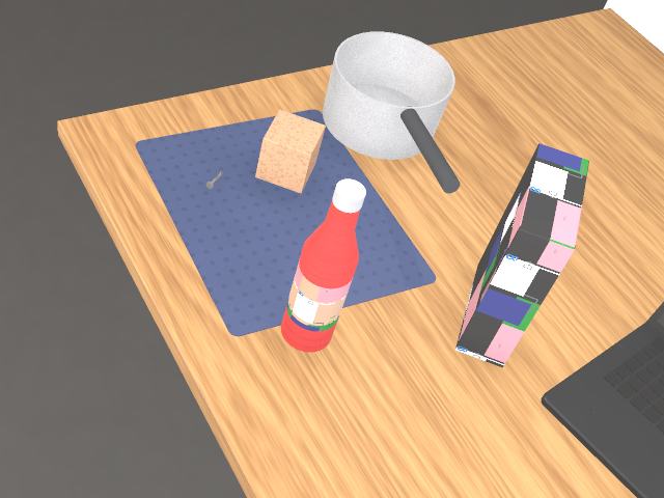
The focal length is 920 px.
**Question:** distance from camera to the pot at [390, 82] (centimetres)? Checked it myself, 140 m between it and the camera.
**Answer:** 140 m can't be right. It looks like about 137.9 cm.

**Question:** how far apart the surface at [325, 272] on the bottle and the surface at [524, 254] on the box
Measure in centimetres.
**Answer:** about 20.5 cm

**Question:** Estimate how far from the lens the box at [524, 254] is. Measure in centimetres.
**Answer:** about 94 cm

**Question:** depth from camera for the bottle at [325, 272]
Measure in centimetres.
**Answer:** about 93.9 cm

